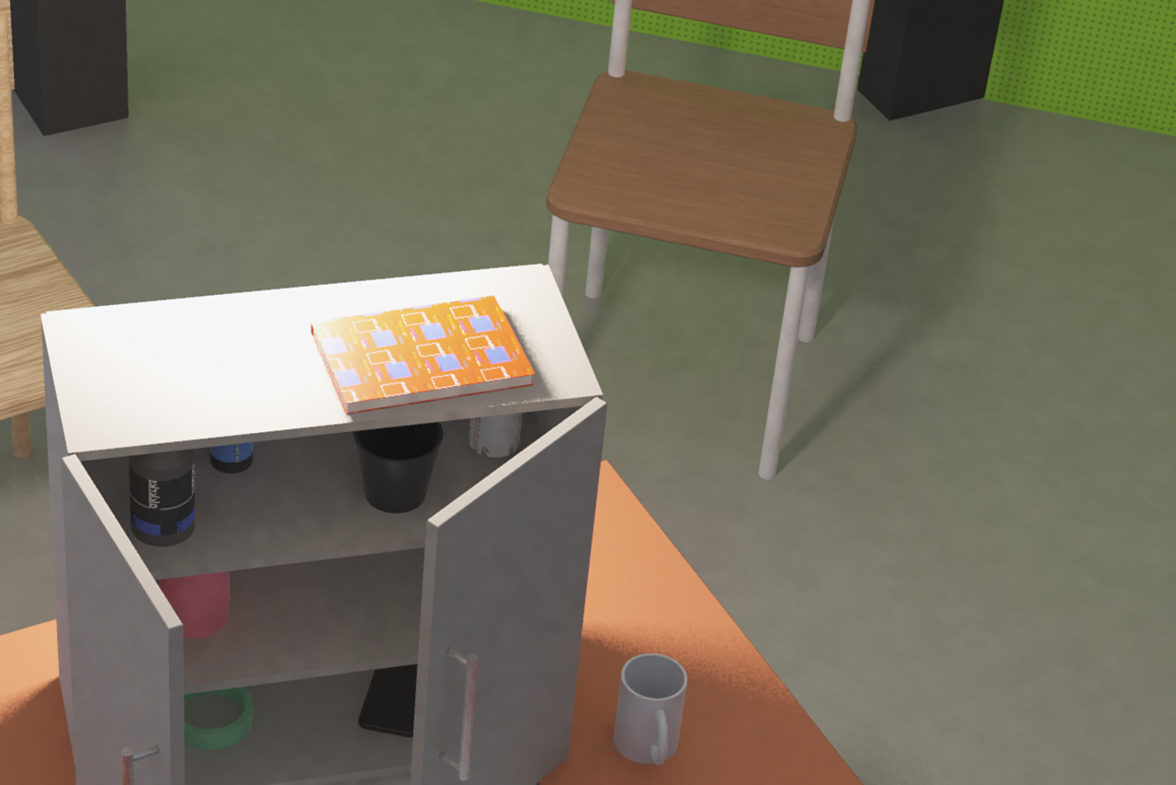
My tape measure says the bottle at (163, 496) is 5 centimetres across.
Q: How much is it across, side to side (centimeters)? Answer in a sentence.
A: Measured across, the bottle at (163, 496) comes to 5 centimetres.
